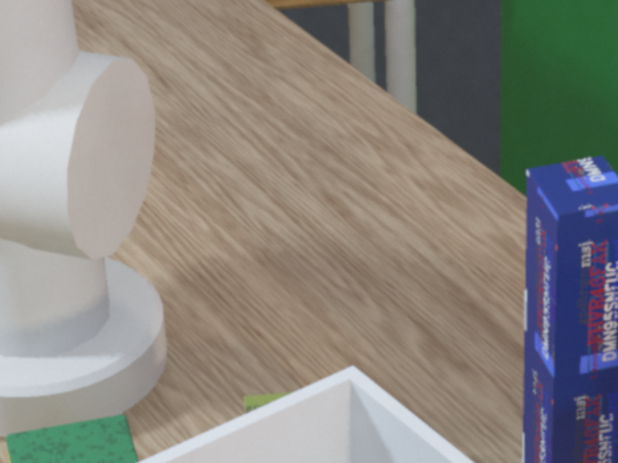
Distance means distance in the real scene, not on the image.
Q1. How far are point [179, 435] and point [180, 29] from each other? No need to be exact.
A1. 46cm

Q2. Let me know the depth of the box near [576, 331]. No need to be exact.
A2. 103cm

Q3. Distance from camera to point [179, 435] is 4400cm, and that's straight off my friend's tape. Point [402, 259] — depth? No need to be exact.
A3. 129cm

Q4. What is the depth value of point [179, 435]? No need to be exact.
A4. That 4400cm doesn't fit this picture. I'd estimate 116cm.

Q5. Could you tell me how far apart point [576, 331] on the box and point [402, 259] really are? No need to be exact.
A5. 27cm

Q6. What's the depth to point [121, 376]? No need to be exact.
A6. 116cm

